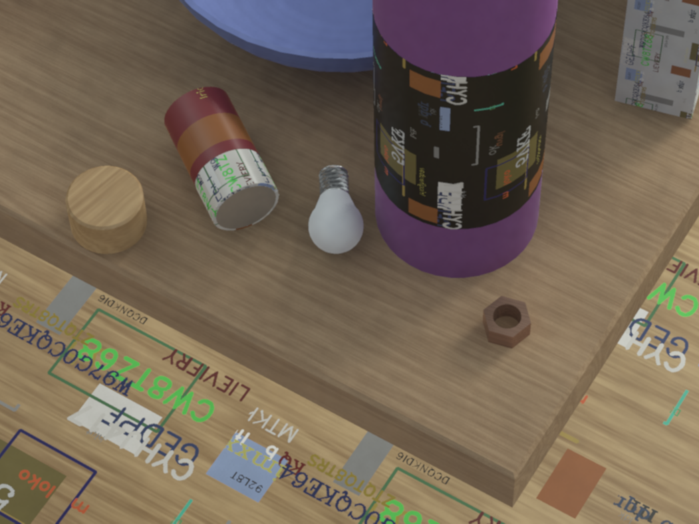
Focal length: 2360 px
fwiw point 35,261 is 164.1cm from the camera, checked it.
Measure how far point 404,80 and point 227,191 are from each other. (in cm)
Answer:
11.8
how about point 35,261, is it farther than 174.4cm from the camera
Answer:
No
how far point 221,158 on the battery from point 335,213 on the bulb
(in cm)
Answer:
5.2
